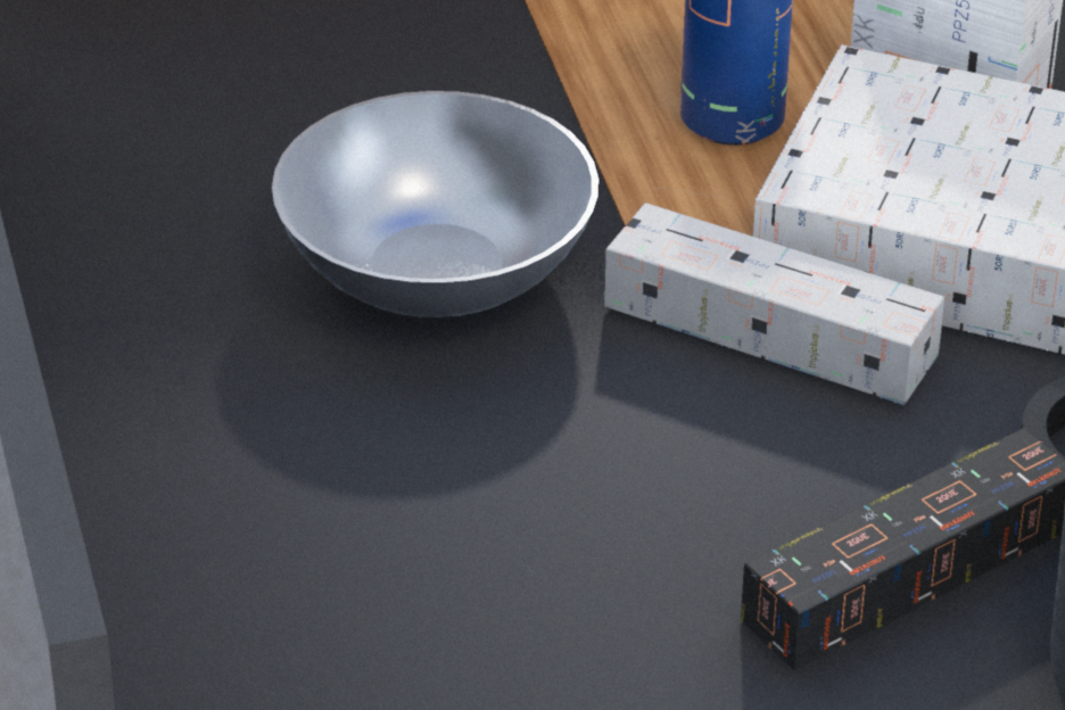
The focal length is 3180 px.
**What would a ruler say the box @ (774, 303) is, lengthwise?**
Roughly 0.6 feet.

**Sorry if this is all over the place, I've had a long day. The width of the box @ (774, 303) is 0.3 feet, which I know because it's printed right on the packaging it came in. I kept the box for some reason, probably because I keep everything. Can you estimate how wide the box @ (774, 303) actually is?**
0.3 feet.

